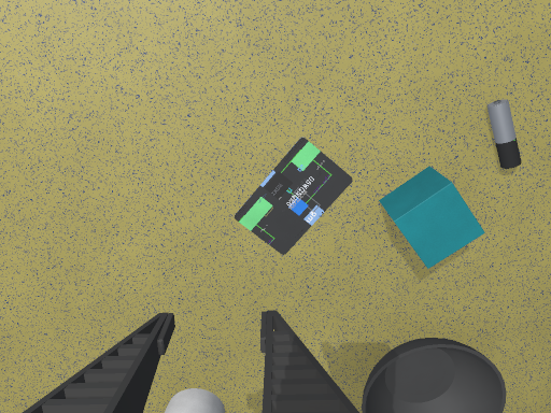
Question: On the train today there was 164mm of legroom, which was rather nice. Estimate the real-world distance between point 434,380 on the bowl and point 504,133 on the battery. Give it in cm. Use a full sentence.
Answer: Point 434,380 on the bowl and point 504,133 on the battery are 23 cm apart.

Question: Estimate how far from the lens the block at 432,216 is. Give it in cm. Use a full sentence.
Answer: Seen from the camera, the block at 432,216 lies at a depth of 31 cm.

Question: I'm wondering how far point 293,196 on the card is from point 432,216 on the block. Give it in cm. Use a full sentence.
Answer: The segment joining point 432,216 on the block and point 293,196 on the card has a length of 10.5 cm.

